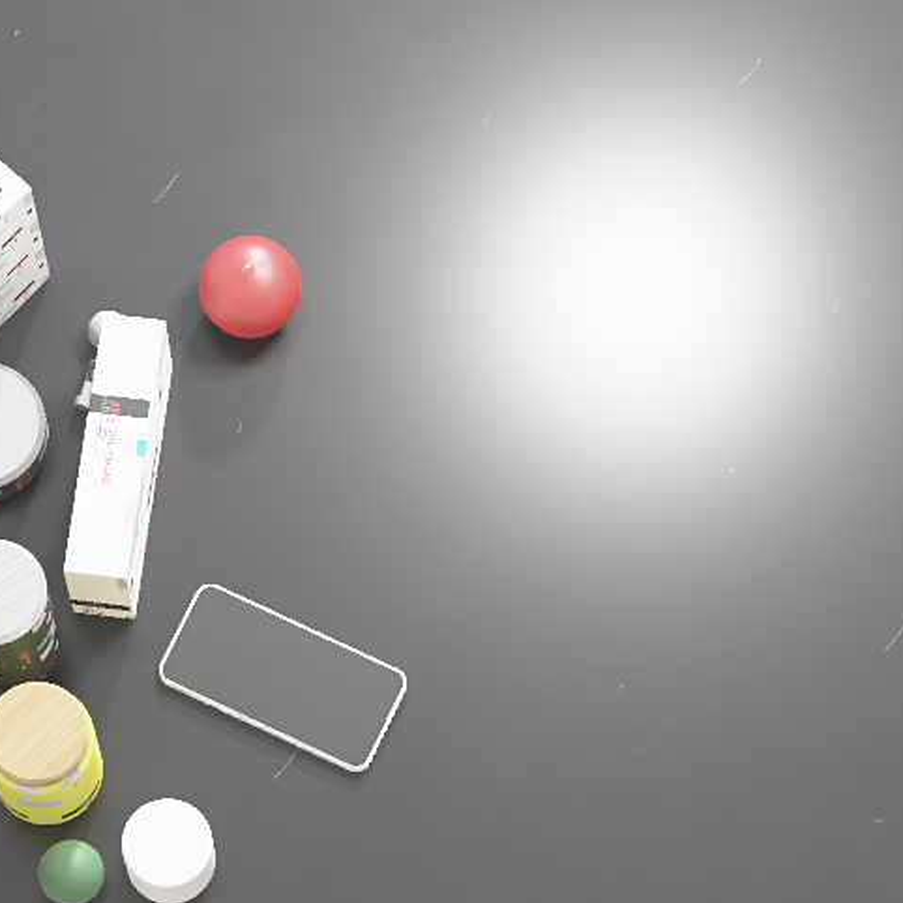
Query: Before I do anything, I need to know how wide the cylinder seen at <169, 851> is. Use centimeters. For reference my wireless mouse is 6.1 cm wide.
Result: 5
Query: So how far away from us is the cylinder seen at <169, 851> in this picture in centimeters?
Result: 294
